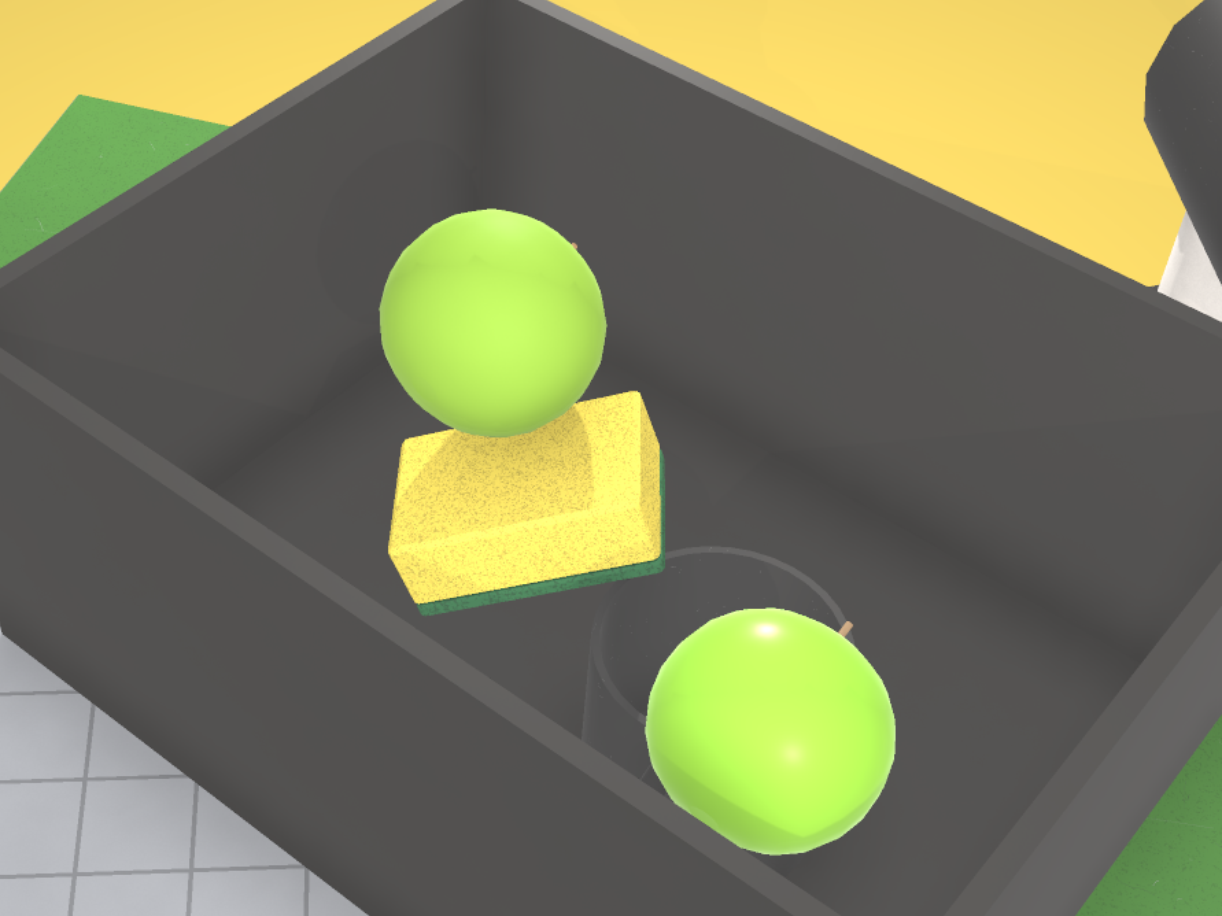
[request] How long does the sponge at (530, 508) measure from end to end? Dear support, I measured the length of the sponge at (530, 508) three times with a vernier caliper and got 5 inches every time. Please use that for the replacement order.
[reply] 5 inches
